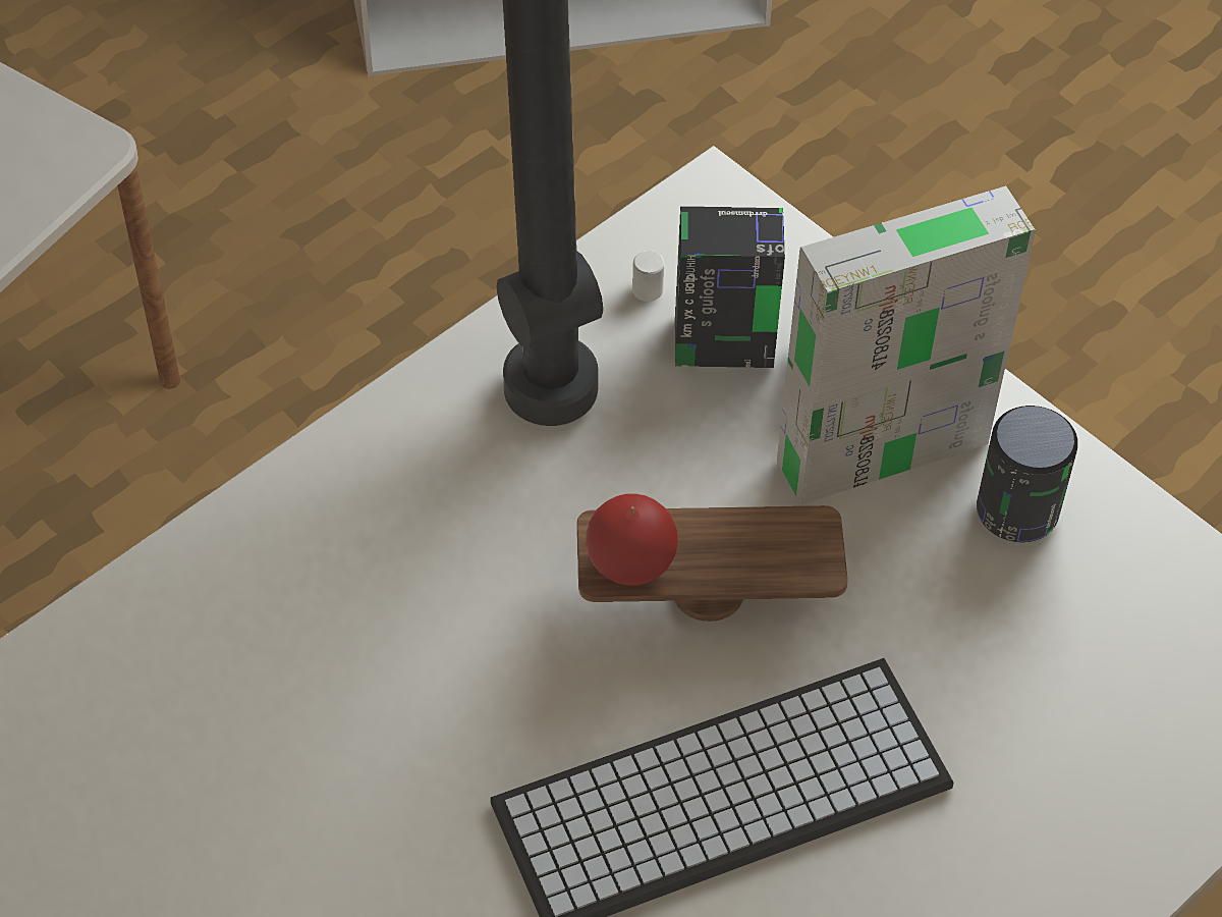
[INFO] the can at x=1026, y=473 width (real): 0.07 m
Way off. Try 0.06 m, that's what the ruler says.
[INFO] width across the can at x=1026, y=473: 0.06 m
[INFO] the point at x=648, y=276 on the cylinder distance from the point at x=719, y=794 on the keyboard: 0.45 m
